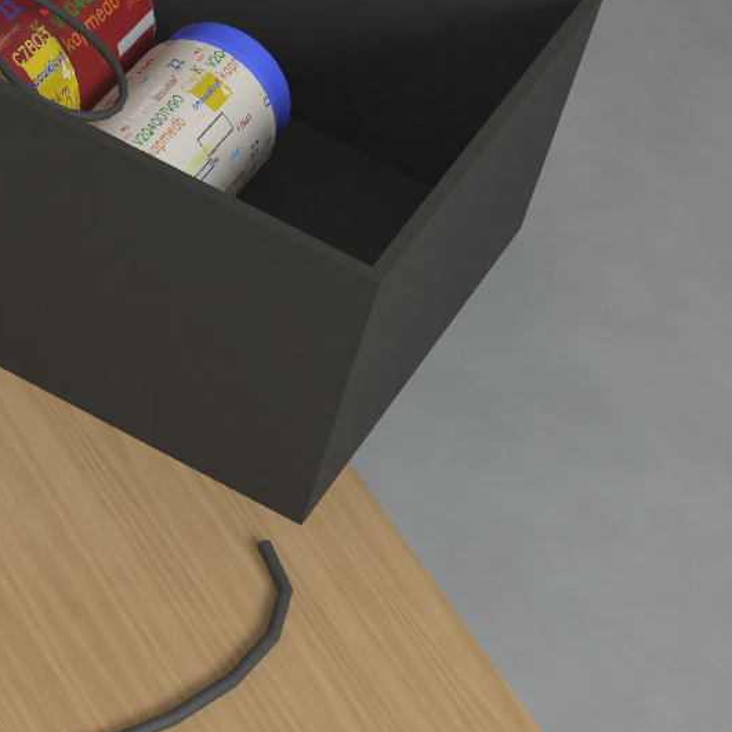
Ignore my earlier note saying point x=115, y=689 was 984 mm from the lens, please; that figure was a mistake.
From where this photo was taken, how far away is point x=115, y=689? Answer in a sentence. In camera coordinates, point x=115, y=689 has a depth of 1085 mm.
